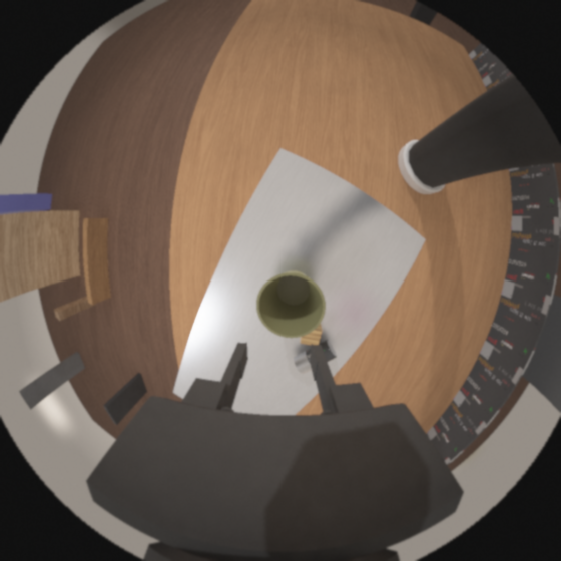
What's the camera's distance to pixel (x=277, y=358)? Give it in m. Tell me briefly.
Roughly 0.314 m.

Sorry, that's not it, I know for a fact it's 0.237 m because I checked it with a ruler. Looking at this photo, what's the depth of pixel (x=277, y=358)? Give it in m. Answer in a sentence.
The camera is 0.237 m from pixel (x=277, y=358).

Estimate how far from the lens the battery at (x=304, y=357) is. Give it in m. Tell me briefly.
0.212 m.

